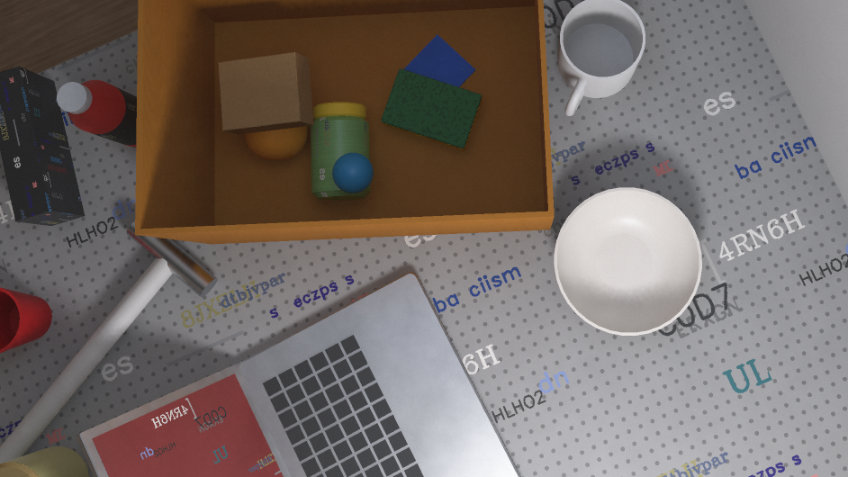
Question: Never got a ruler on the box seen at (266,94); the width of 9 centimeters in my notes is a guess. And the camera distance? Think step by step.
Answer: Real size: about 9.3 cm
Edge pixels: (220, 98), (310, 88)
Size in the image = sqrt((310 - 220)^2 + (98 - 88)^2) = 91 px
Focal length: about 1010 px
Depth = focal length * real size / size in the image = 1010 * 9.3 / 91 = 103.2 cm
